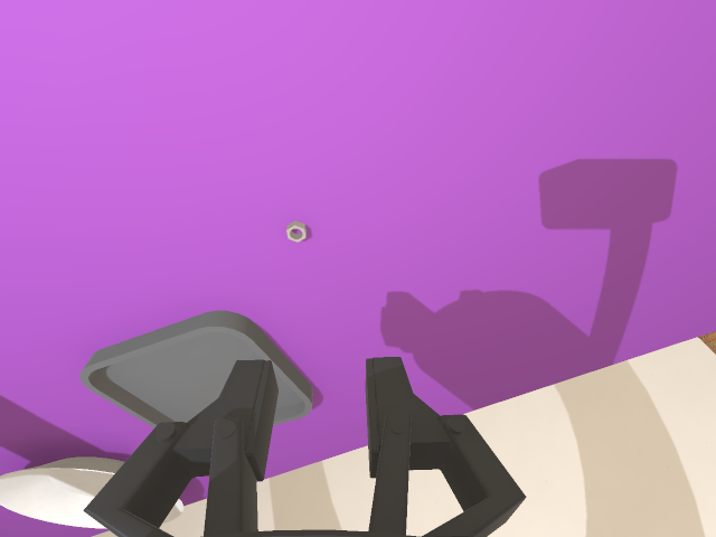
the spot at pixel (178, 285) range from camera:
0.213 m
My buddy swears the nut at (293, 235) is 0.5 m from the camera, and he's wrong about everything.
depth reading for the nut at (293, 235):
0.191 m
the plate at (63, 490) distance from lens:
0.39 m
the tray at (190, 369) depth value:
0.262 m
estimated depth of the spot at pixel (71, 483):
0.381 m
